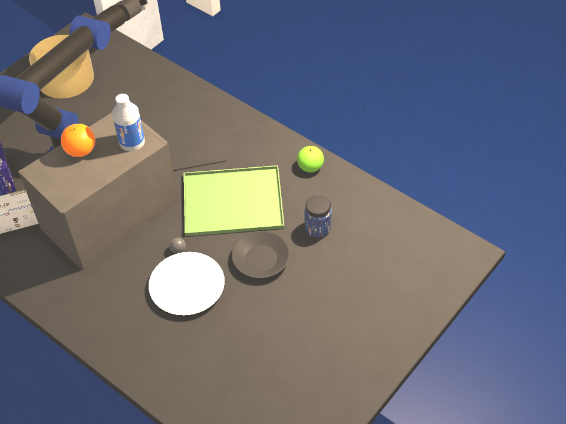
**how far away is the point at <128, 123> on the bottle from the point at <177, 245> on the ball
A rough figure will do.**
0.3 m.

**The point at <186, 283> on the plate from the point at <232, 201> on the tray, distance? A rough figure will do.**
0.3 m.

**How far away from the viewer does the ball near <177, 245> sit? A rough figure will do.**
2.3 m.

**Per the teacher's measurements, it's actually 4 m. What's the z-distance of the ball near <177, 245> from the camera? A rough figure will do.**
4 m.

